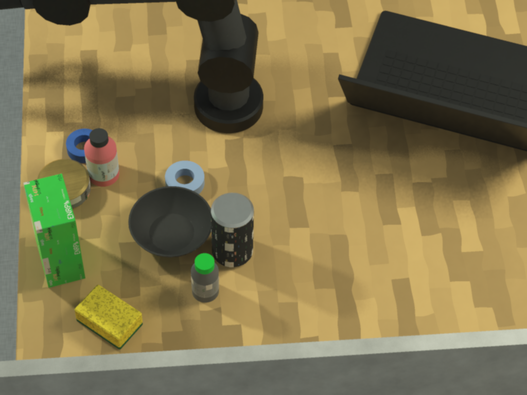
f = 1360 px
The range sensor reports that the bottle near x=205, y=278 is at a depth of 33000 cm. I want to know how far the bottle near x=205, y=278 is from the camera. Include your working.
33000 cm can't be right, so I'll go by the picture.
Physical span ~ 4.1 cm
Endpoints: (191, 278), (218, 277)
Apparent span = sqrt((218 - 191)**2 + (278 - 277)**2) = 27 px
Distance from the camera = focal length * physical span / apparent span = 1360 * 4.1 / 27 = 206.5 cm
